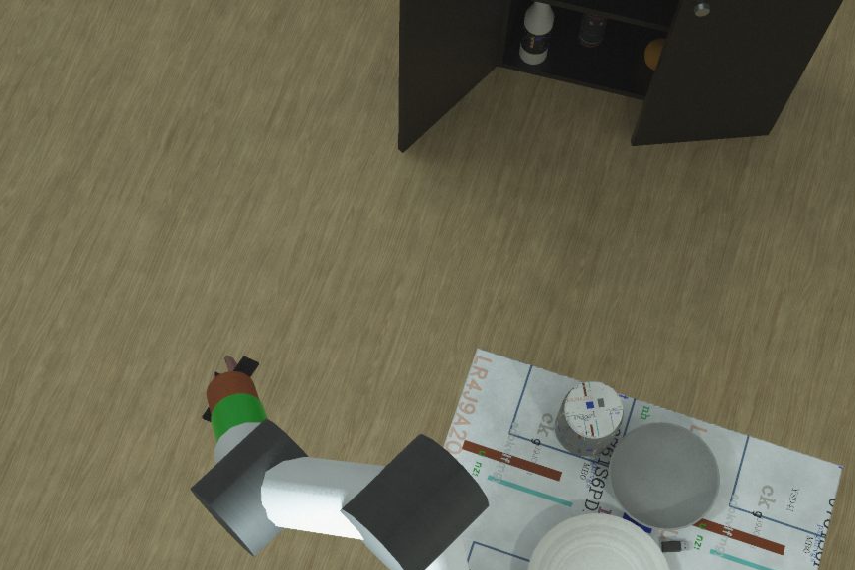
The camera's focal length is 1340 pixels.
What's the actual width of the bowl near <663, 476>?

0.16m

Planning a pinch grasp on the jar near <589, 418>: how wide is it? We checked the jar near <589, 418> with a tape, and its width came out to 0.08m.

0.08m

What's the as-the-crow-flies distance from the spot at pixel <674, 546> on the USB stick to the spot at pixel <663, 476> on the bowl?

0.1m

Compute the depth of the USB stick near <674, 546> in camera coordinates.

1.79m

